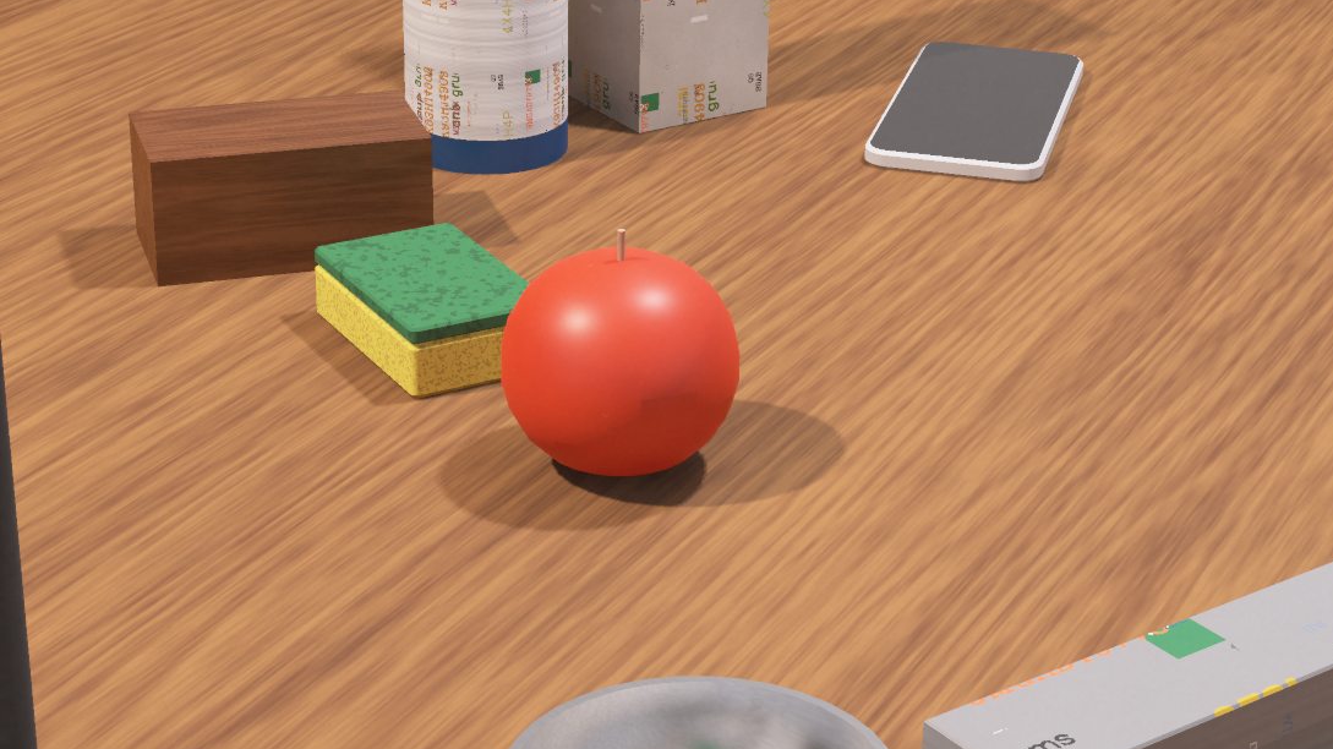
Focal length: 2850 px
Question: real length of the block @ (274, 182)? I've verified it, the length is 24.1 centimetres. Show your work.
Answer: Physical span = 24.1 cm (your figure)
There's nothing to calculate: the length is 24.1 cm.
